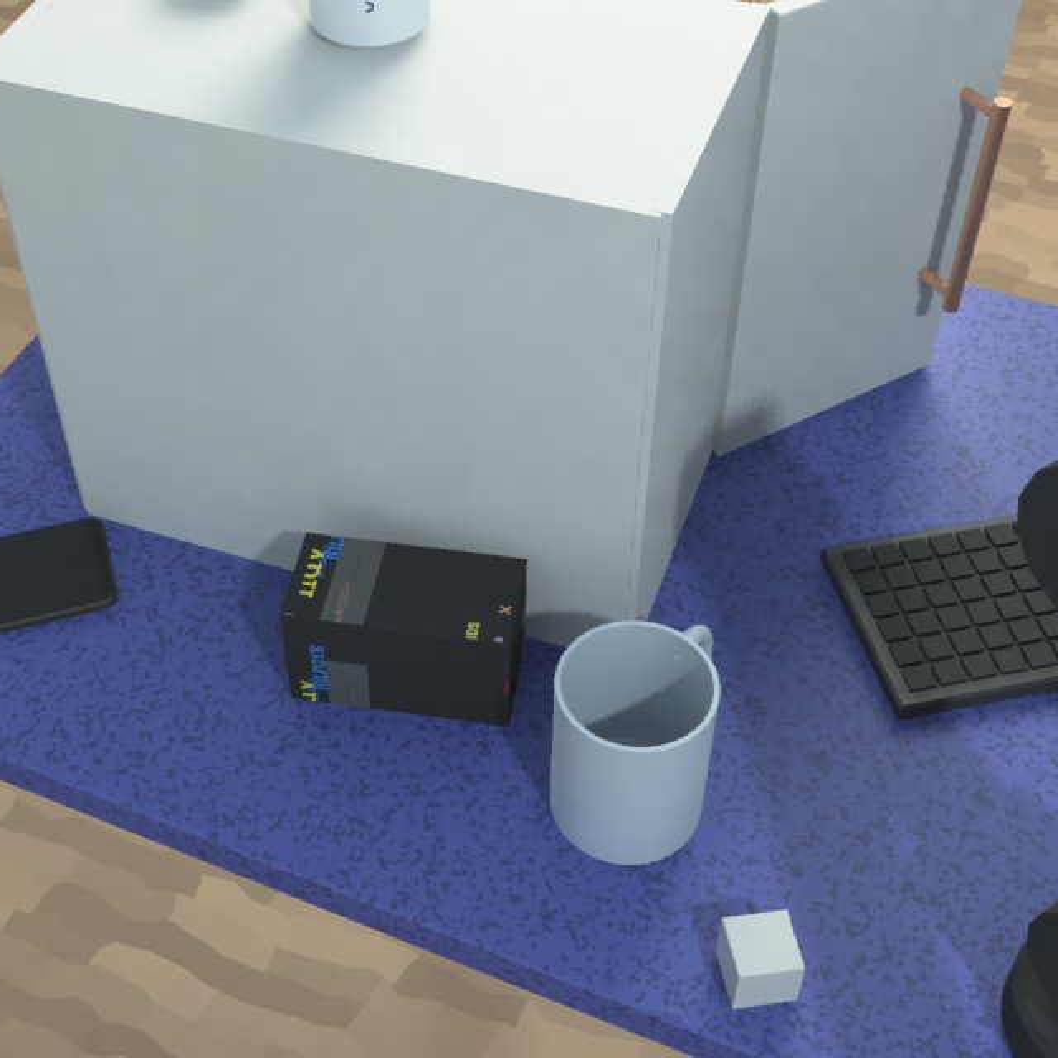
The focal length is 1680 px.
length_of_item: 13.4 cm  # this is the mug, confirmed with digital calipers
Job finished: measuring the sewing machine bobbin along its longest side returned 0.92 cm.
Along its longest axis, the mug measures 13.4 cm.
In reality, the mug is 8.2 cm wide.
